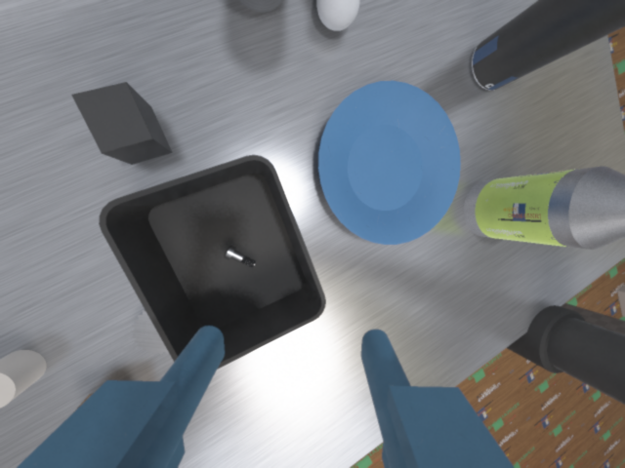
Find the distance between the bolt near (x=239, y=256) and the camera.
20.7 centimeters
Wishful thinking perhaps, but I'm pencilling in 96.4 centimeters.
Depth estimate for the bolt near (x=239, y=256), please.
20.7 centimeters
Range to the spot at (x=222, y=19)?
19.7 centimeters
